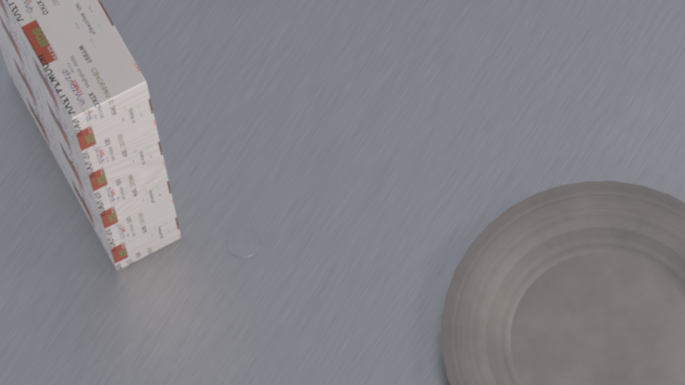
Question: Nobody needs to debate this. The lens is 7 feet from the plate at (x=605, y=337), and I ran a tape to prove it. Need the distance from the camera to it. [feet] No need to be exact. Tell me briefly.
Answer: The scene depth at the plate at (x=605, y=337) is 7 feet.

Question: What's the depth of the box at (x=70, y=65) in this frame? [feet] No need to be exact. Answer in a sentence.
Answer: The distance between the lens and the box at (x=70, y=65) is 6 feet.

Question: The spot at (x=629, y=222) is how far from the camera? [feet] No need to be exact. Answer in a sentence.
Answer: In camera coordinates, the spot at (x=629, y=222) has a depth of 7 feet.

